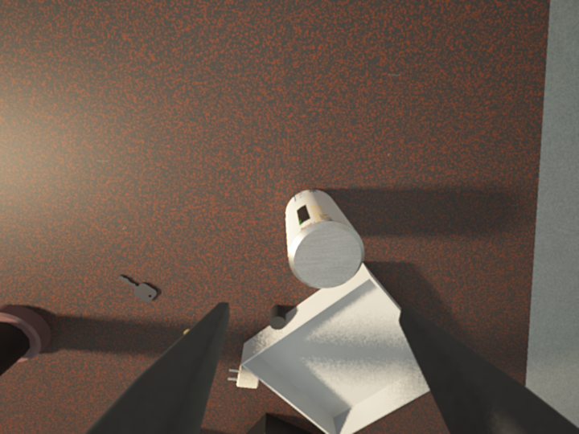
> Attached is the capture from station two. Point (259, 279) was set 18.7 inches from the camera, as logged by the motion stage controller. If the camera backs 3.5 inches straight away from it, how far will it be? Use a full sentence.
It works out to 22.2 inches.
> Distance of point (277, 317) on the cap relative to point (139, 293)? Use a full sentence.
A string stretched from point (277, 317) on the cap to point (139, 293) would measure 10.3 inches.
